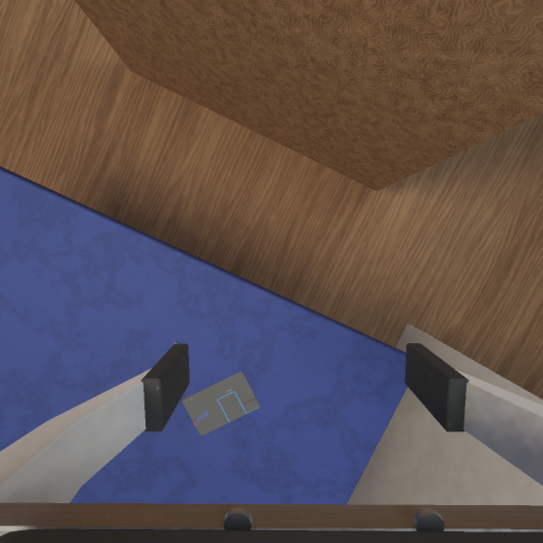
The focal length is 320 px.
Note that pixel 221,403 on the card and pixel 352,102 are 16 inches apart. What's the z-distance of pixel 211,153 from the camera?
29 inches
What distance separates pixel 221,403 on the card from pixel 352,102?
16 inches
